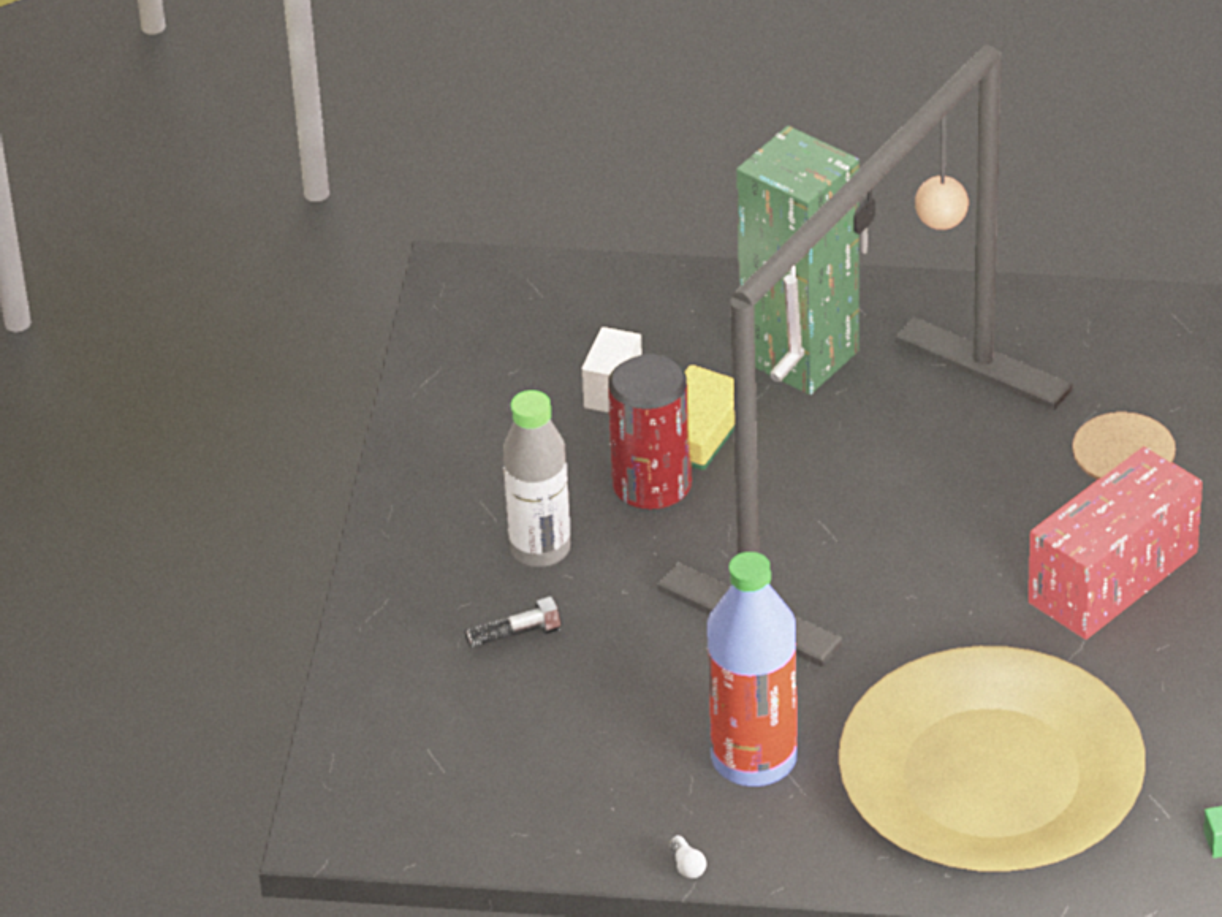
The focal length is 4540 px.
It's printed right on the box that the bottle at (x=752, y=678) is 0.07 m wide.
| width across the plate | 0.25 m. |
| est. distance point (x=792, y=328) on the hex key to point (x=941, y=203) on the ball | 0.23 m. |
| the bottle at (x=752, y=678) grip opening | 0.07 m. |
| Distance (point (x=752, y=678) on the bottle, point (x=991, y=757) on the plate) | 0.23 m. |
